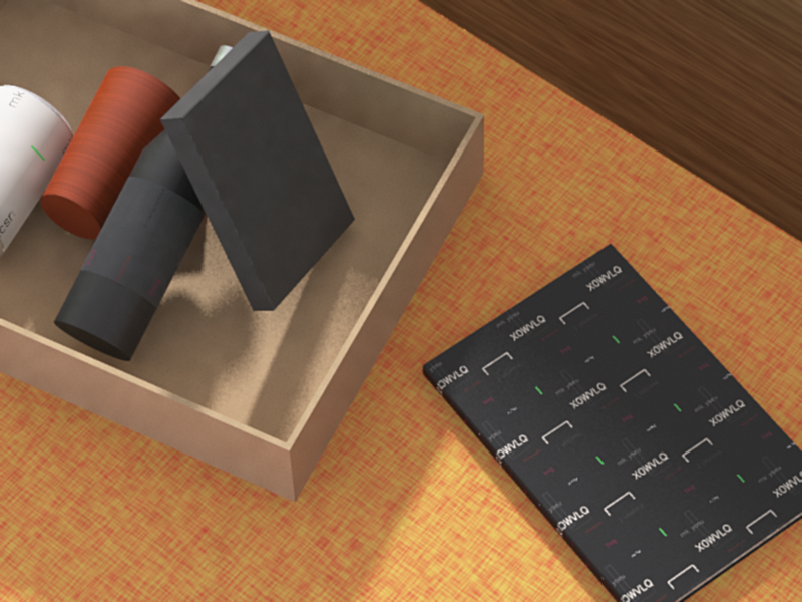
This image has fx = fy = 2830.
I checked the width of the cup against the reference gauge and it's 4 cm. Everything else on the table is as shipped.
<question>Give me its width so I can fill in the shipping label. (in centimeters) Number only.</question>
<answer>4</answer>
